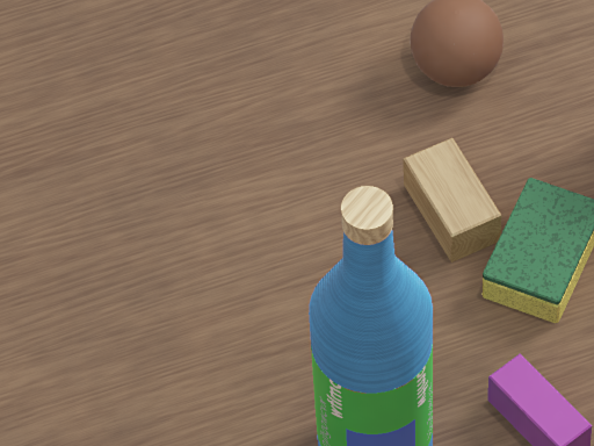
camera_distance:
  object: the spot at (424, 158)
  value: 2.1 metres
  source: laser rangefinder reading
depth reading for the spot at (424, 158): 2.1 metres.
